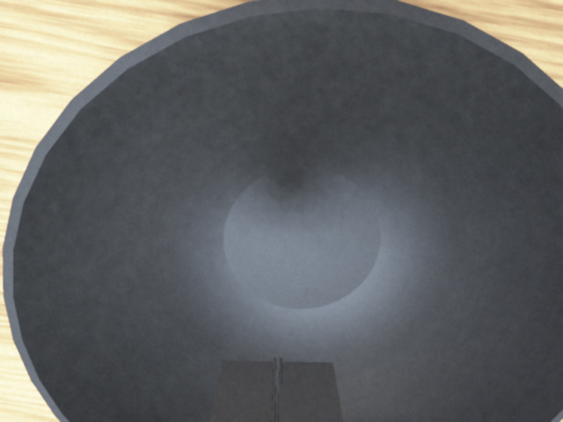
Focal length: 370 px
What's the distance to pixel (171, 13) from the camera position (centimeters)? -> 14.9 centimeters
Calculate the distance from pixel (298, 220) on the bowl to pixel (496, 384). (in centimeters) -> 10.7 centimeters
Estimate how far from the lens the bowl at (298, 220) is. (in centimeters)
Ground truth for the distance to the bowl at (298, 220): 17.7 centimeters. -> 17.7 centimeters
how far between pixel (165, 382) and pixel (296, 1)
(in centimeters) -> 16.1 centimeters
